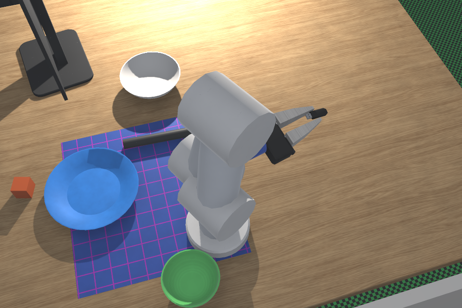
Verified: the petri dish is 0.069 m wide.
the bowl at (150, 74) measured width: 0.16 m.
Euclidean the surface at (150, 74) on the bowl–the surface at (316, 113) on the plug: 0.51 m.
